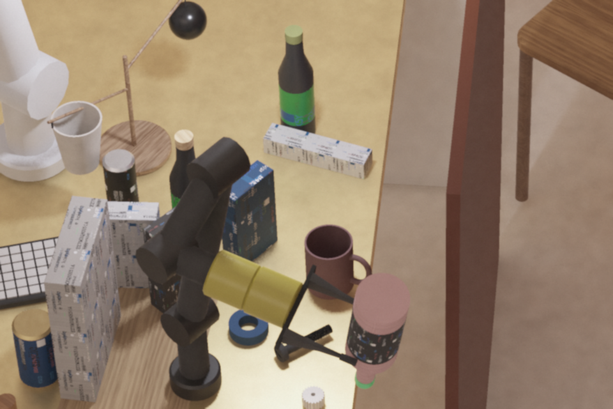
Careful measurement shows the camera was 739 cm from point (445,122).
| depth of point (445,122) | 739 cm |
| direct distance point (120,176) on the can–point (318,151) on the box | 45 cm |
